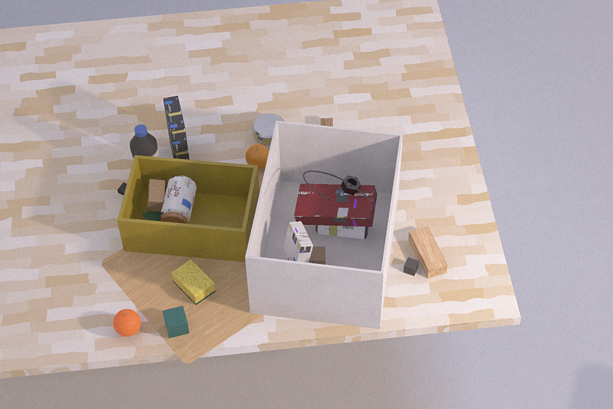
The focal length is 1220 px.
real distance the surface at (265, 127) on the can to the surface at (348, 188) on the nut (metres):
0.4
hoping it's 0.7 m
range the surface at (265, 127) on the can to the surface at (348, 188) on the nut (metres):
0.4
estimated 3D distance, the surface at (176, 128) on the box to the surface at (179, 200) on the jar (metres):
0.2
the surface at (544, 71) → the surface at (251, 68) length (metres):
1.4
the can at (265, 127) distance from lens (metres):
3.1
